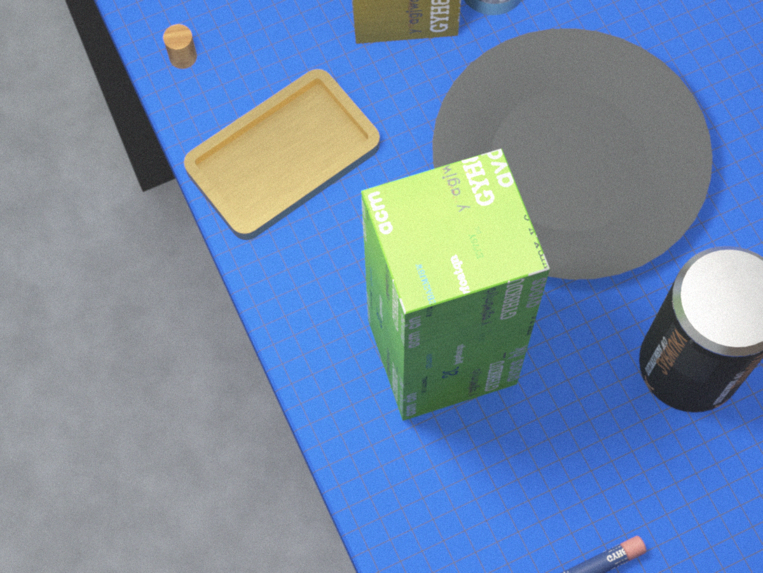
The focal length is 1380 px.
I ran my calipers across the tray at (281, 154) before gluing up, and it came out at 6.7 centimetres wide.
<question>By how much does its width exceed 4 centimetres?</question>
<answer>2.7 centimetres</answer>
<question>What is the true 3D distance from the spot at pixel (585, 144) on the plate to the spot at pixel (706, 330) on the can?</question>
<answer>Around 18.9 centimetres</answer>
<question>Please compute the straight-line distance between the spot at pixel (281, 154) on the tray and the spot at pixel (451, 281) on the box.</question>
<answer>Around 24.6 centimetres</answer>
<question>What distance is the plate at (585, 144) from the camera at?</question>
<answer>Around 82.1 centimetres</answer>
